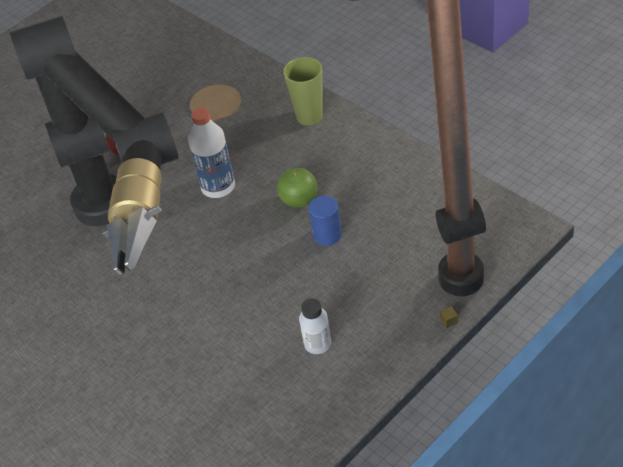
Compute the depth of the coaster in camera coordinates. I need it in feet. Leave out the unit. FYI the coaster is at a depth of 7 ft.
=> 7
